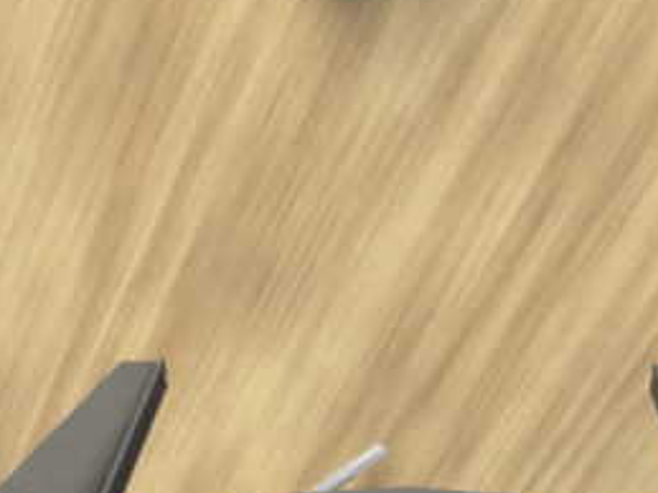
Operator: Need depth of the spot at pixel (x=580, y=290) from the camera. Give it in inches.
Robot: It's 9.6 in away.
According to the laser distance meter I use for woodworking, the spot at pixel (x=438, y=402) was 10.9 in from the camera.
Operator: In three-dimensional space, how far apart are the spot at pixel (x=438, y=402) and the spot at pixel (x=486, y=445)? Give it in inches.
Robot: Straight line: 0.8 in.
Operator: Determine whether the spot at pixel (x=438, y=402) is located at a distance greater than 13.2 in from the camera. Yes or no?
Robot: no
